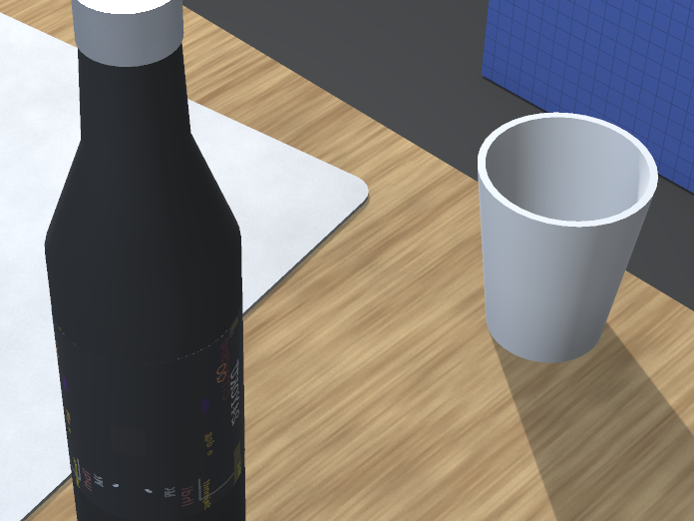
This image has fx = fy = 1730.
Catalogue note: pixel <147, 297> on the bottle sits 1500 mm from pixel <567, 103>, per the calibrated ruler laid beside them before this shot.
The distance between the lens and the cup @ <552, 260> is 601 mm.
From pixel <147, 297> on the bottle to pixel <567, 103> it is 1500 mm.
